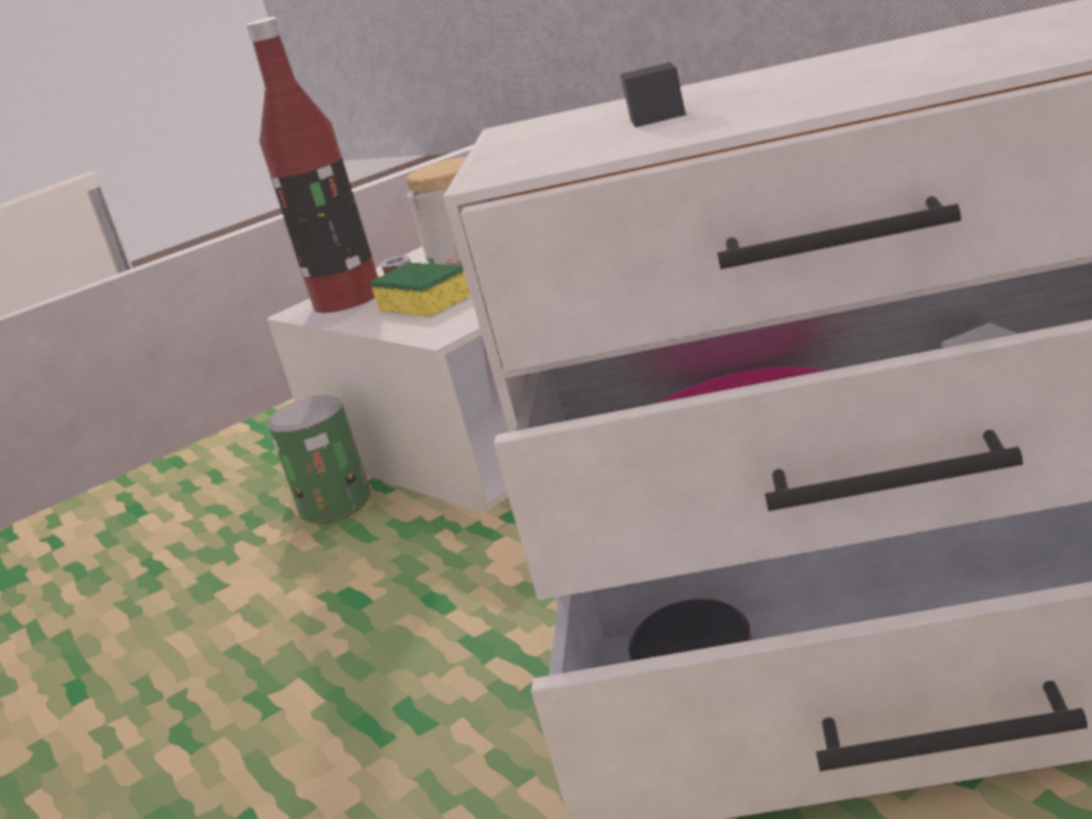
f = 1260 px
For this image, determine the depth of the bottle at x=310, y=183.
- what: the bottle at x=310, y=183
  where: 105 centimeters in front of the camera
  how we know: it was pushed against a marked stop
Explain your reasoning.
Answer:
Distance from the camera: about 105.0 cm (from the question)
There's nothing to calculate: the depth is 105.0 cm.
